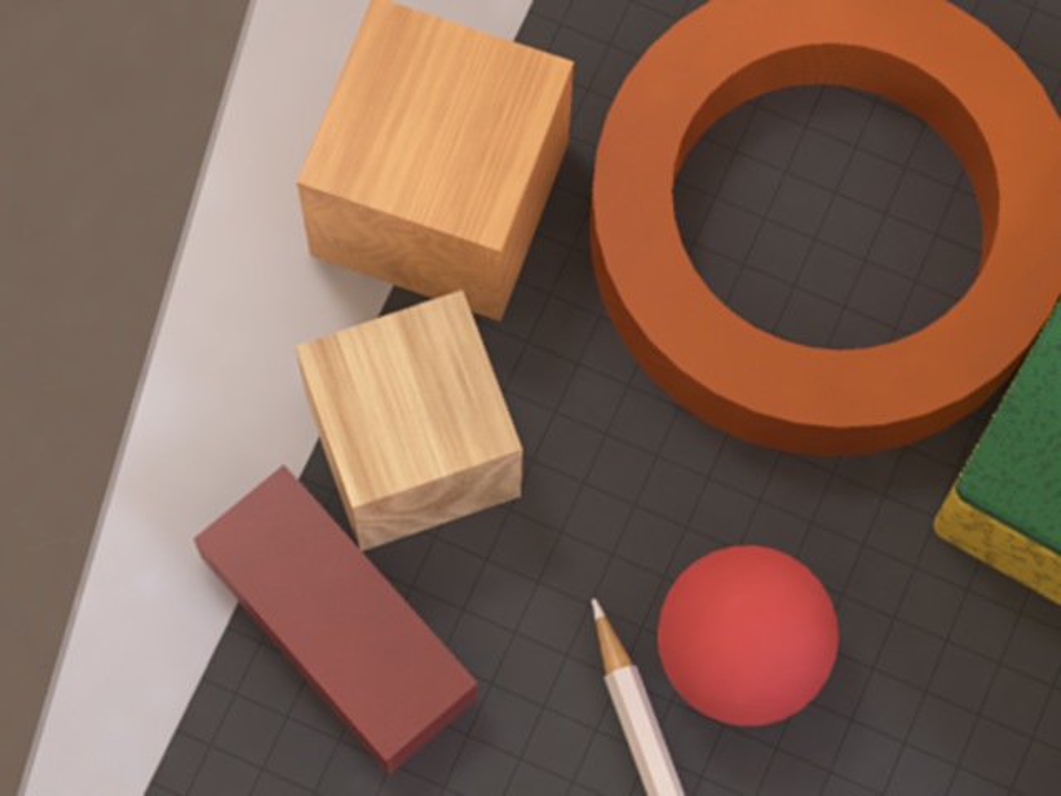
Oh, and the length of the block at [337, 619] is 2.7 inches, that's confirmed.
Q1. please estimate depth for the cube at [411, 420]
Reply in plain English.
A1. 24.7 inches from the camera.

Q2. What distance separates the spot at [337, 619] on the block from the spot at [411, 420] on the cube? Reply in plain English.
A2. I get 1.9 inches.

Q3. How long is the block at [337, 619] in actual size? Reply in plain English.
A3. 2.7 inches end to end.

